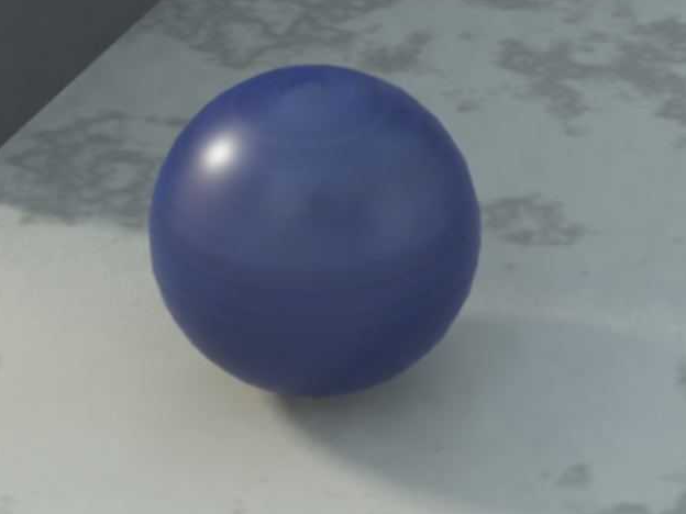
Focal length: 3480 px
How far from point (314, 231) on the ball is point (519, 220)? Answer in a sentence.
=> The direct distance between point (314, 231) on the ball and point (519, 220) works out to 0.068 m.
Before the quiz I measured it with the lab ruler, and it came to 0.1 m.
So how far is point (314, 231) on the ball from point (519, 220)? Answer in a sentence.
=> The distance from point (314, 231) on the ball to point (519, 220) is 0.1 m.
